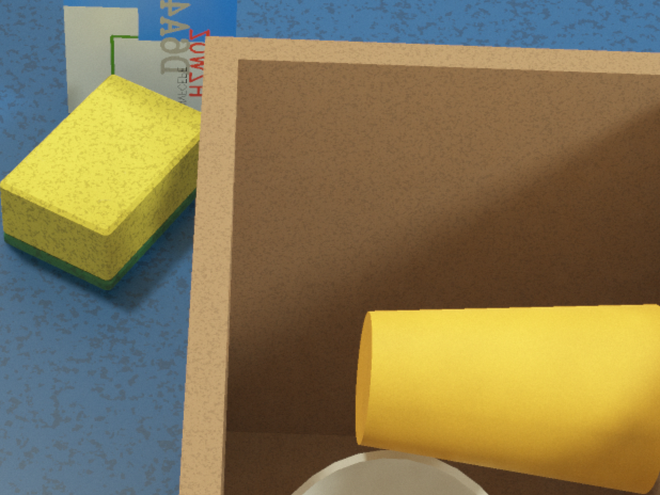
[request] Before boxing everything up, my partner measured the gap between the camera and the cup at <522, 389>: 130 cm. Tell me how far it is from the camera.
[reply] 130 cm.
